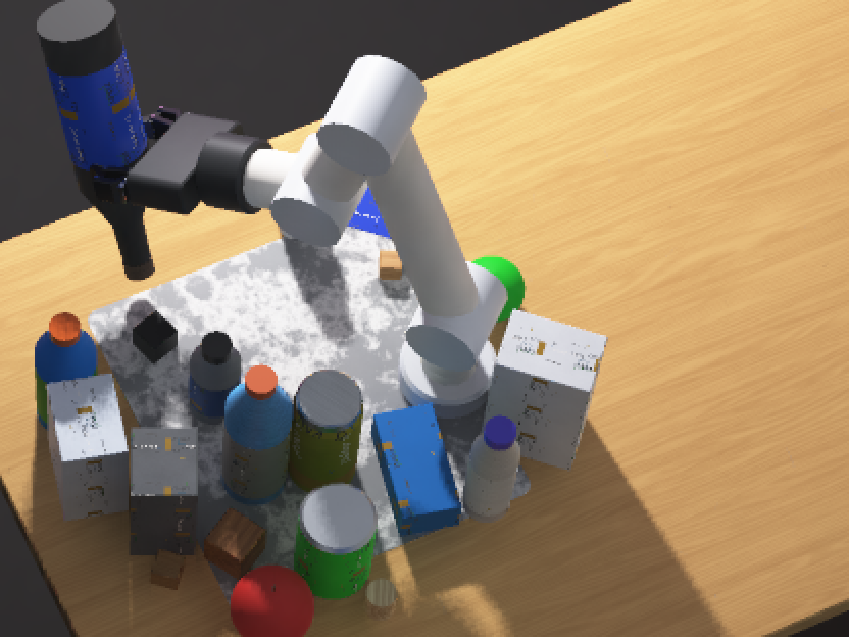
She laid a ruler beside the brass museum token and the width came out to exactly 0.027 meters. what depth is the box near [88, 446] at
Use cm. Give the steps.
Actual span ≈ 6.9 cm
Opposite edges: (52, 453), (124, 440)
Span in pixels = √((124 − 52)² + (453 − 440)²) = 73 px
Focal length ≈ 3420 px
Depth = focal length × actual span ÷ span in pixels = 3420 × 6.9 ÷ 73 = 323.3 cm
